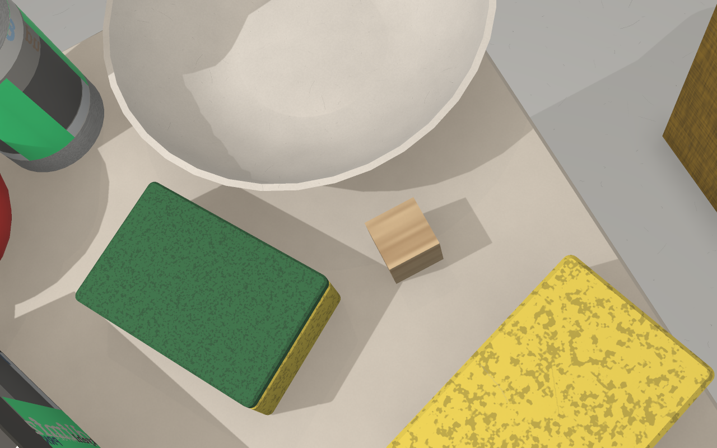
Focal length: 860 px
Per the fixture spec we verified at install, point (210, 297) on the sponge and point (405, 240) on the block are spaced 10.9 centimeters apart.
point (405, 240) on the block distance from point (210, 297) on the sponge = 10.9 centimeters
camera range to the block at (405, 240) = 46.3 centimeters
